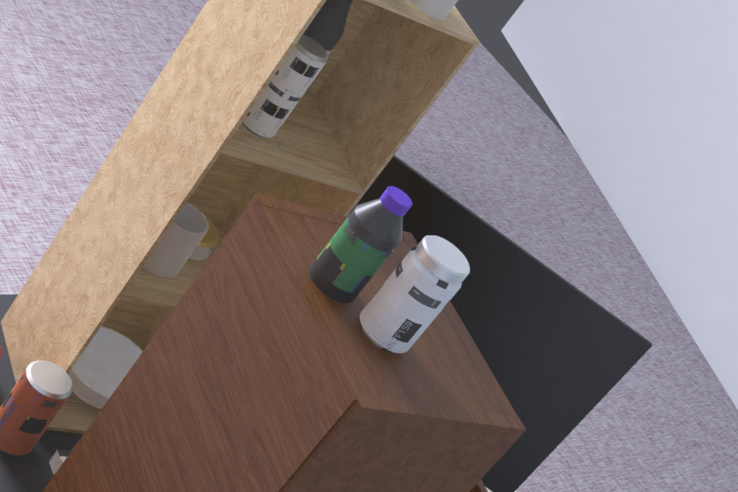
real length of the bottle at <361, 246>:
13 cm
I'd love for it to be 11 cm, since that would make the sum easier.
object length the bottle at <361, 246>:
13 cm
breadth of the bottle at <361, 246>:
6 cm
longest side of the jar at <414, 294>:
13 cm
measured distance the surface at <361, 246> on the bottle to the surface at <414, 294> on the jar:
7 cm
